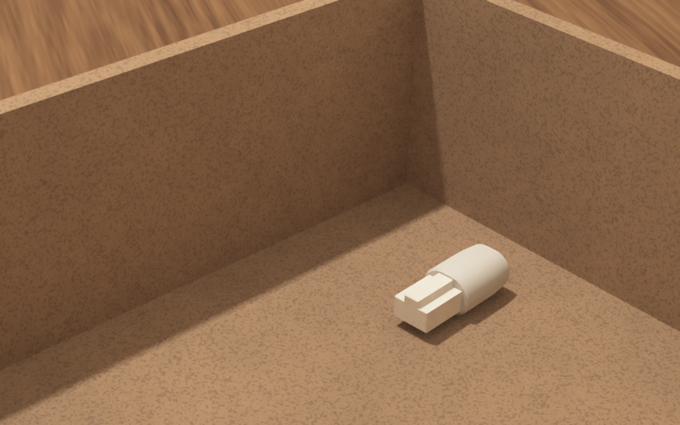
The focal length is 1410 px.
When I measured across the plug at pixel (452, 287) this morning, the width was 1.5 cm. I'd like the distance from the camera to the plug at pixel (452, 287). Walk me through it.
Real size ≈ 1.5 cm (as stated)
Opposite edges: (436, 265), (465, 312)
Apparent size = √((465 - 436)² + (312 - 265)²) = 55 px
Depth = focal length × real size / apparent size = 1410 × 1.5 / 55 = 38.5 cm
